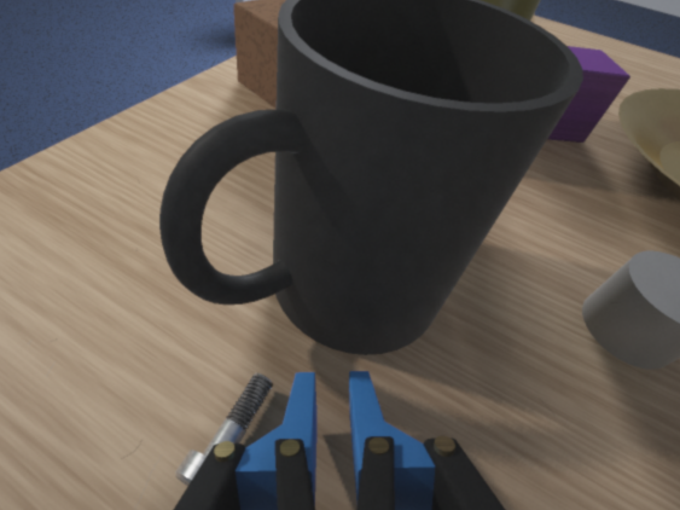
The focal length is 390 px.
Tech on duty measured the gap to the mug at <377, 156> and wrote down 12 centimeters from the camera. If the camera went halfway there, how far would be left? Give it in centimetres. 6 centimeters
